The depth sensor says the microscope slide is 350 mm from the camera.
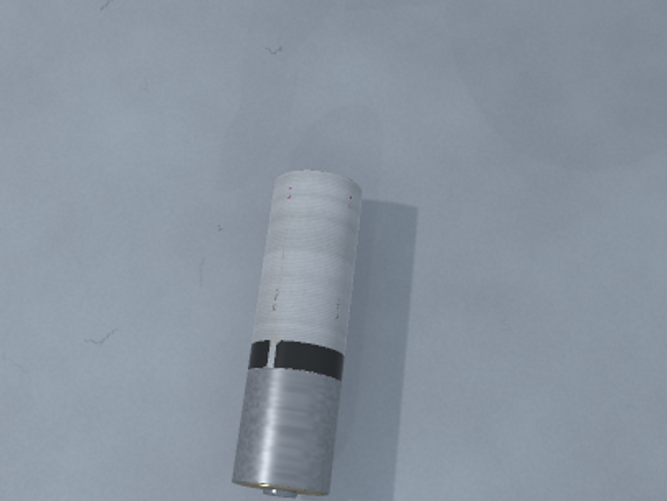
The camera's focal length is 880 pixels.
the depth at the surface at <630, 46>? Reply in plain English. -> It's roughly 246 mm from the lens.
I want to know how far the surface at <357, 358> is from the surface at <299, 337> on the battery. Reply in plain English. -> Somewhere around 26 mm.
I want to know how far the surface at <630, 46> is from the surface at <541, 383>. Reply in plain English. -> I get 99 mm.
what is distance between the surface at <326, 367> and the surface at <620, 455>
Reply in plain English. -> Around 77 mm, point to point.
